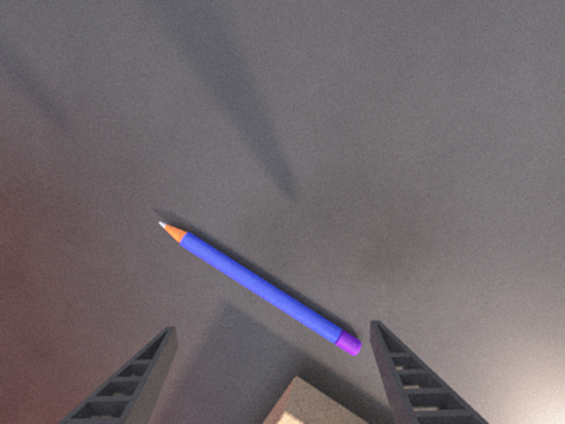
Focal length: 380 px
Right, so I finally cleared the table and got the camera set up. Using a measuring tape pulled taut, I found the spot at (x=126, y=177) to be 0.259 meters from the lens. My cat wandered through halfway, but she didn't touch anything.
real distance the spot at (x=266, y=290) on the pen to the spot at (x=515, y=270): 0.145 meters.
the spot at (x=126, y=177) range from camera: 0.259 meters.
